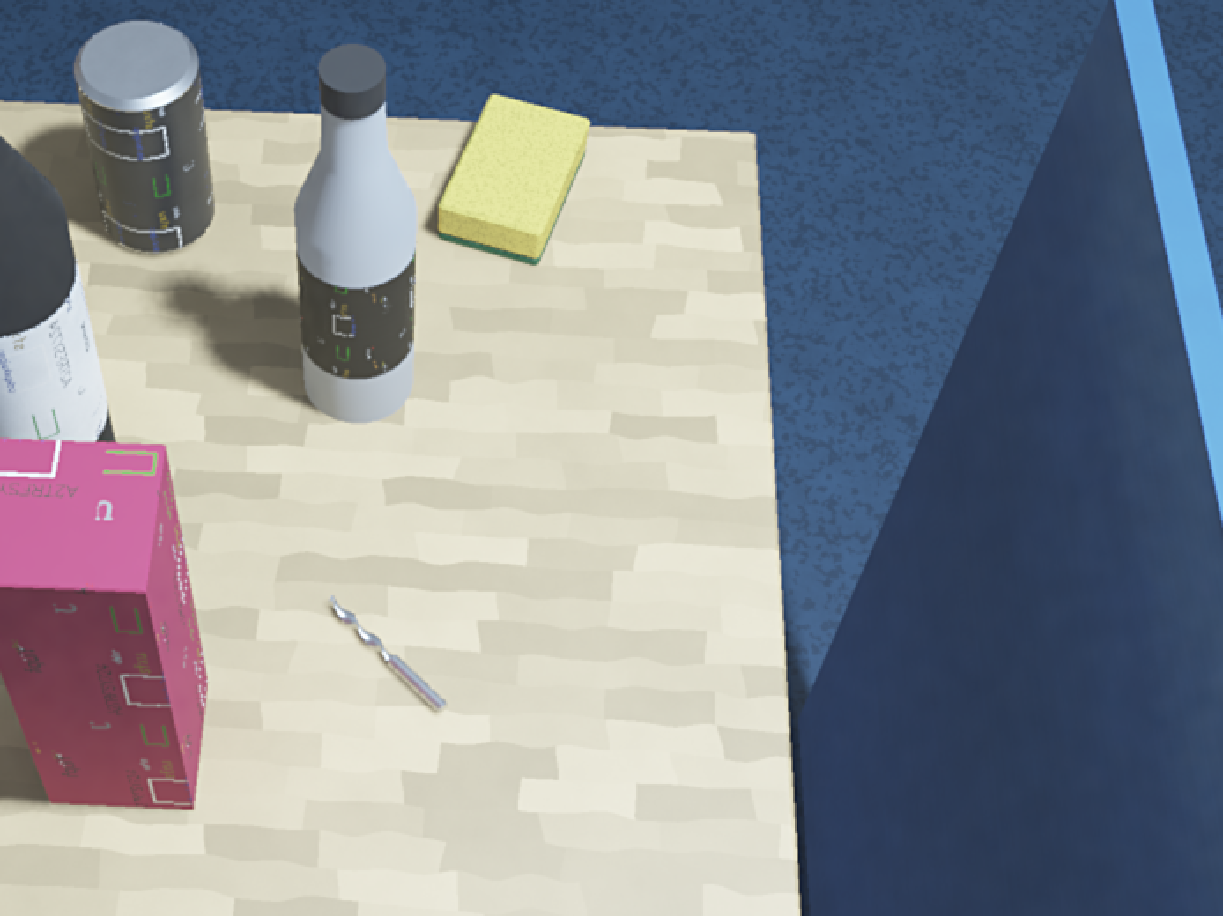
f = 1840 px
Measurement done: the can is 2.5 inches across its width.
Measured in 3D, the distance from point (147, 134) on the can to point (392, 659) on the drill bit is 12.1 inches.
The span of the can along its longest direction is 5.1 inches.
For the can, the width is 2.5 inches.
